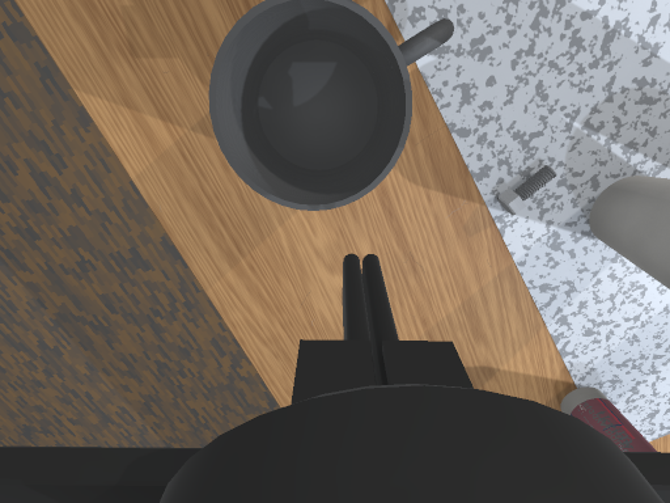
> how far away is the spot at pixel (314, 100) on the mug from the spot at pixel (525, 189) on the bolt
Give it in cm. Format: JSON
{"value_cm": 17.1}
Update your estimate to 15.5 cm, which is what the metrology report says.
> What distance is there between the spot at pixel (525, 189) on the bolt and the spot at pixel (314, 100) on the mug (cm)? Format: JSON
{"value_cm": 15.5}
